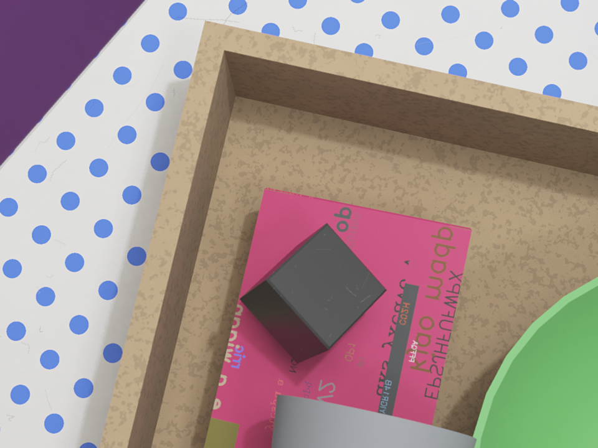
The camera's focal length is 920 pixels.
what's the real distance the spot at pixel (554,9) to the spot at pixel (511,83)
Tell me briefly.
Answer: Straight line: 44 mm.
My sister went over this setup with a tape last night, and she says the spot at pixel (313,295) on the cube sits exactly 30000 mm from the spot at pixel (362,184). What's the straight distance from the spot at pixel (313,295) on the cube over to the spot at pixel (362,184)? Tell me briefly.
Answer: 30000 mm can't be right. It looks like about 108 mm.
